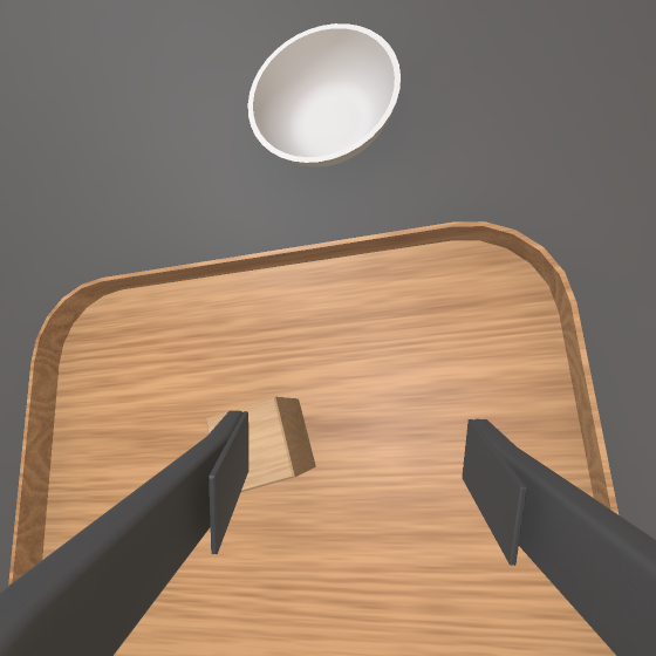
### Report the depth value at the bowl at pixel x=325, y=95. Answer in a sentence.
The distance from the camera to the bowl at pixel x=325, y=95 is 237 millimeters.

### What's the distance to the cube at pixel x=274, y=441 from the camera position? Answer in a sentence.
The cube at pixel x=274, y=441 is at a depth of 169 millimeters.

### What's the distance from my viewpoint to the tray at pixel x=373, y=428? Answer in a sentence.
In camera coordinates, the tray at pixel x=373, y=428 has a depth of 194 millimeters.

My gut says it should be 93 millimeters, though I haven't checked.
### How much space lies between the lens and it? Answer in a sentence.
The tray at pixel x=373, y=428 sits 194 millimeters from the camera.

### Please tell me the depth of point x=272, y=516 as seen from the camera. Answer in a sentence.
Point x=272, y=516 is at a depth of 197 millimeters.

